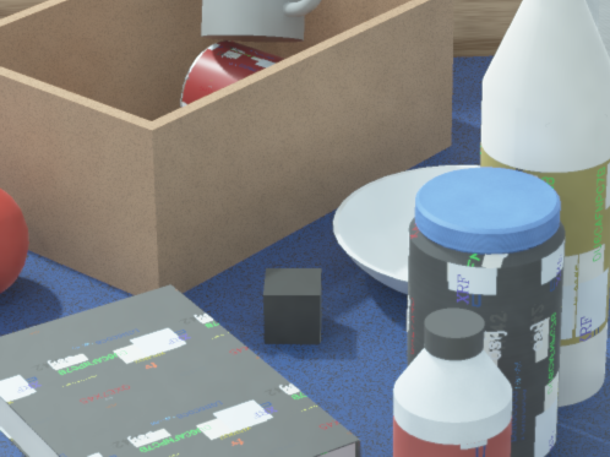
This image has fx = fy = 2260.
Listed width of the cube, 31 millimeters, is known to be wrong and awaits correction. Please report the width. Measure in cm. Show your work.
Distance ~ 134.8 cm
Opposite edges: (263, 306), (321, 306)
Size in pixels = 321 - 263 = 58 px
Physical size = distance * size in pixels / focal length = 134.8 * 58 / 2260 = 3.5 cm
